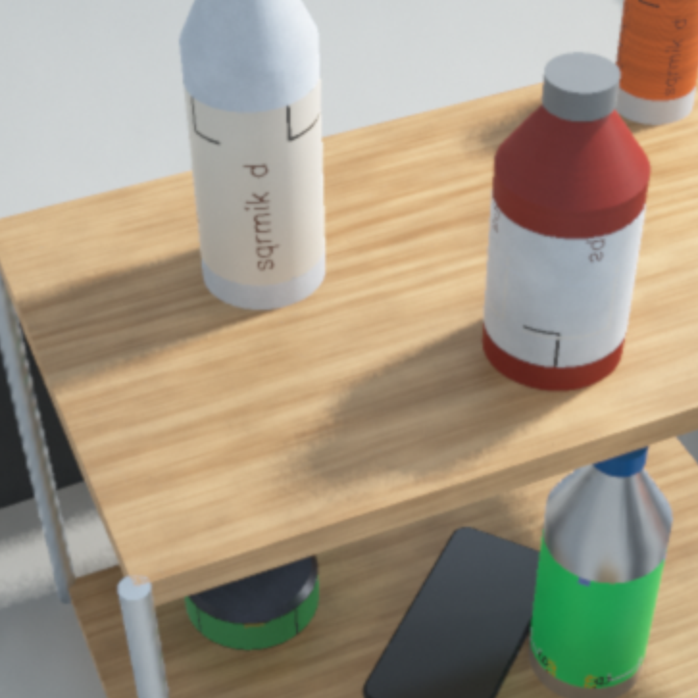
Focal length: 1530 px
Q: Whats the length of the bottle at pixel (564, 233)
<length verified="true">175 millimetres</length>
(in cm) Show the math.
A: Real size = 17.5 cm, as given
There's nothing to calculate: the length is 17.5 cm.
